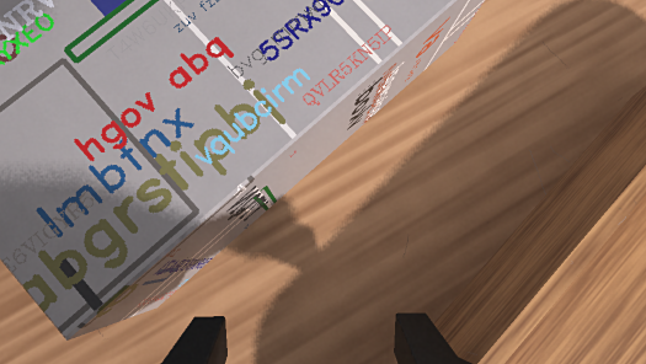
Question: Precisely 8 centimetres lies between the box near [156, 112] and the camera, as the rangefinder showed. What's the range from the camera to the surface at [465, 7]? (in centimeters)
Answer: 10.1

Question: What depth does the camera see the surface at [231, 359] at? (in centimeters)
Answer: 11.5

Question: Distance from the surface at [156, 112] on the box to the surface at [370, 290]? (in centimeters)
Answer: 7.7

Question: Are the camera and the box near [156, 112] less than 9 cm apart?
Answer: yes

